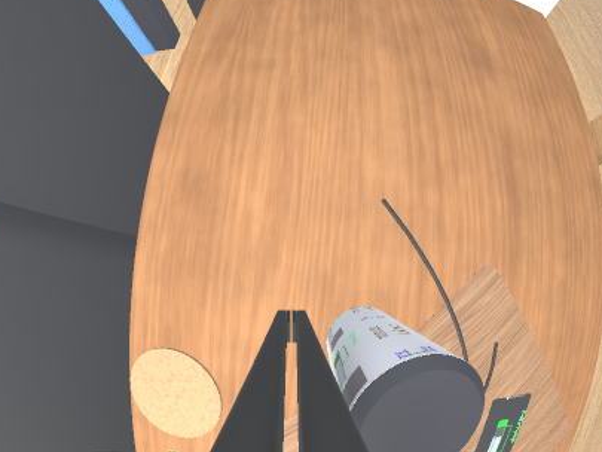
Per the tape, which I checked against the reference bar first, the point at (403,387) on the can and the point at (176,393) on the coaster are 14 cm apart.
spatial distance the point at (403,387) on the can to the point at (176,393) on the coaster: 14 cm
